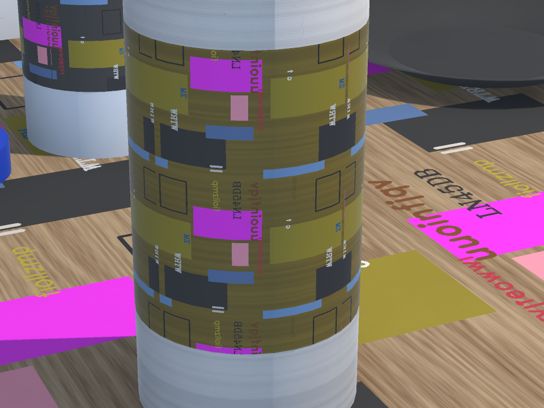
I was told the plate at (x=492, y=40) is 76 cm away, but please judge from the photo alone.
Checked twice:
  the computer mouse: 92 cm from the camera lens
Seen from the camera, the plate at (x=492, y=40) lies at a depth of 98 cm.
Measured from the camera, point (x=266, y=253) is 48 cm away.
